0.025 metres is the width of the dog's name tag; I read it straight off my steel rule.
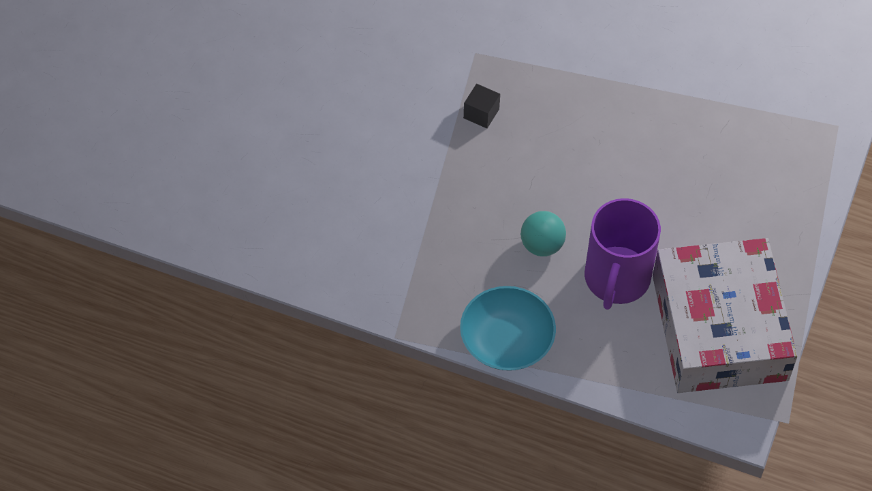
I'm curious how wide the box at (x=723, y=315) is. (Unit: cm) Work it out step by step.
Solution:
Depth ≈ 251.4 cm
Endpoints: (664, 327), (784, 302)
Size in the image = sqrt((784 - 664)^2 + (327 - 302)^2) = 123 px
Focal length ≈ 2080 px
Actual size = depth * size in the image / focal length = 251.4 * 123 / 2080 = 14.9 cm
